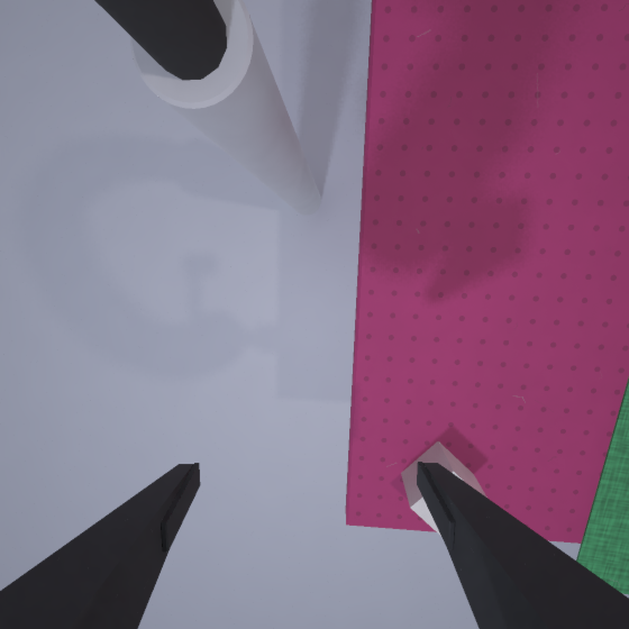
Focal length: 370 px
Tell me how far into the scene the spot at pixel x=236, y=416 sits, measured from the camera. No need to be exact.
approx. 130 centimetres

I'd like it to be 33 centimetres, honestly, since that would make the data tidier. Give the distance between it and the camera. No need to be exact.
approx. 130 centimetres

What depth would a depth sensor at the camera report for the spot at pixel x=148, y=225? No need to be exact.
approx. 120 centimetres

